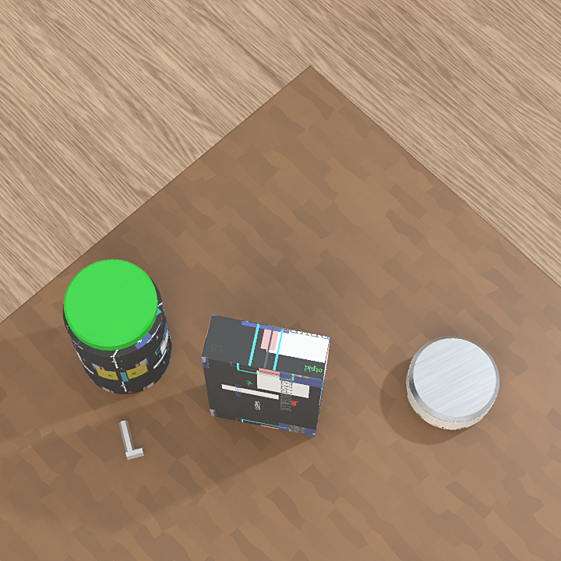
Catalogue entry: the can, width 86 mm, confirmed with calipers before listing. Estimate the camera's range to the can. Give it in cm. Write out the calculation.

Actual span = 8.6 cm (given)
Opposite edges: (411, 362), (492, 403)
Span in pixels = √((492 − 411)² + (403 − 362)²) = 91 px
Focal length ≈ 1230 px
Depth = focal length × actual span / span in pixels = 1230 × 8.6 / 91 = 116.2 cm
